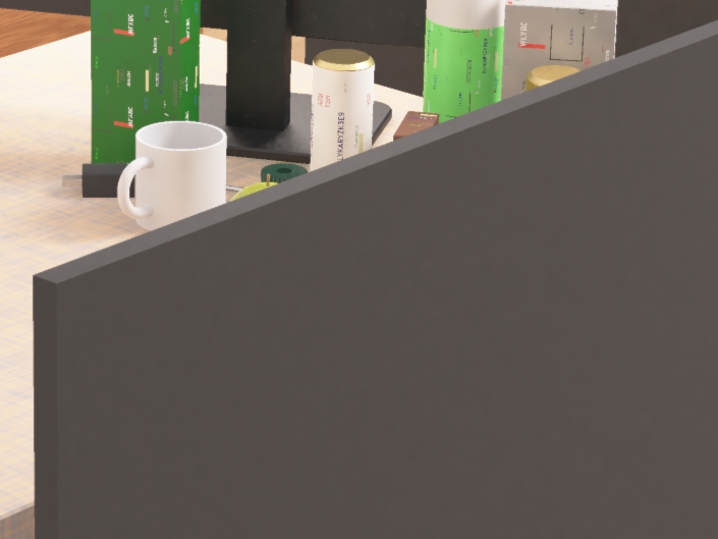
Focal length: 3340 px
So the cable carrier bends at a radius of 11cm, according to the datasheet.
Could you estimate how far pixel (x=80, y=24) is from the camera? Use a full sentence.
The depth of pixel (x=80, y=24) is 511cm.

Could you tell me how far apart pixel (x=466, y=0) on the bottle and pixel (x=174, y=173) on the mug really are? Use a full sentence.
The distance from pixel (x=466, y=0) on the bottle to pixel (x=174, y=173) on the mug is 30cm.

